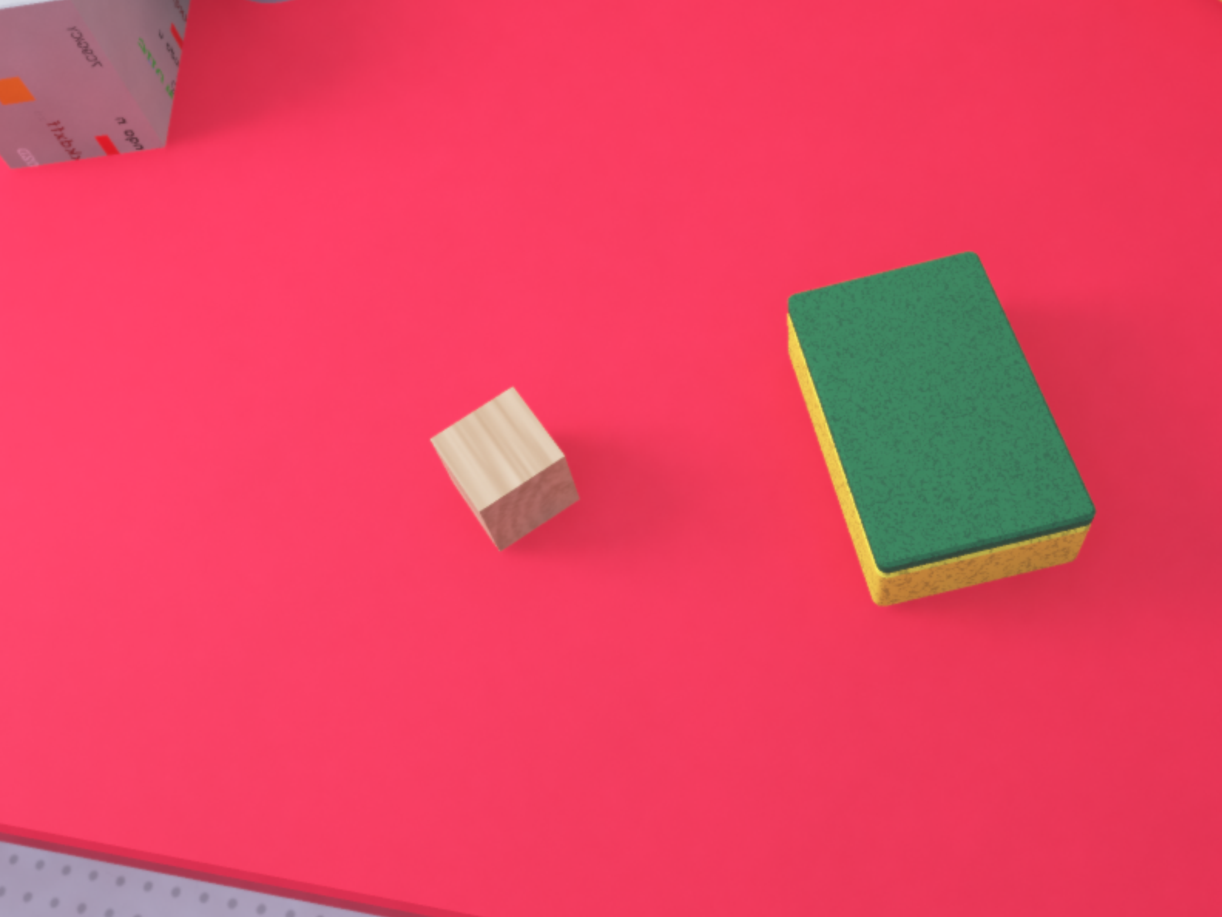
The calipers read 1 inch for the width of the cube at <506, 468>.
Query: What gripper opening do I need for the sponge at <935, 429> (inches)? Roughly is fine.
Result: 2 inches wide.
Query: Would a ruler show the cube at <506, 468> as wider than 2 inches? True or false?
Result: False
